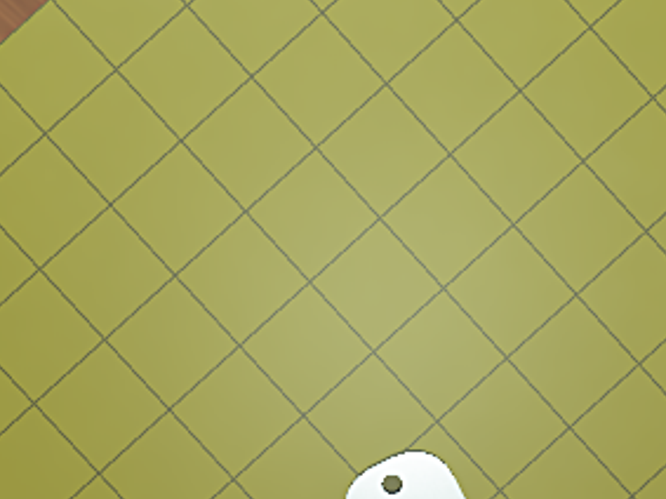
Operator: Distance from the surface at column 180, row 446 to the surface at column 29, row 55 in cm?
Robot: Somewhere around 8 cm.
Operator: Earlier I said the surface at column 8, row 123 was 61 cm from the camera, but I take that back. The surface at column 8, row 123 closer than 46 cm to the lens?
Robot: yes
